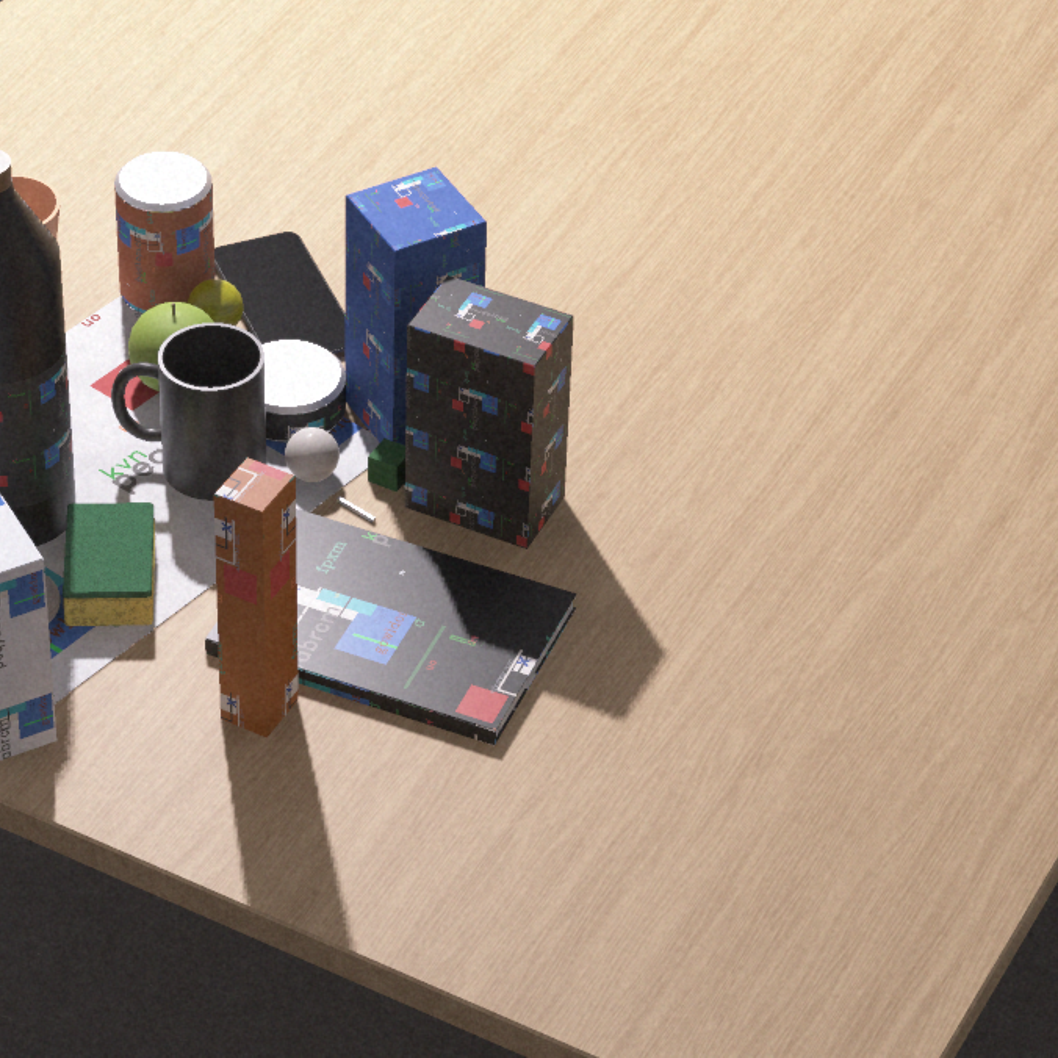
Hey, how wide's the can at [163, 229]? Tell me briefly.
It's about 0.07m across.

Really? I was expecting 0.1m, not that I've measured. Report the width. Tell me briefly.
0.07m

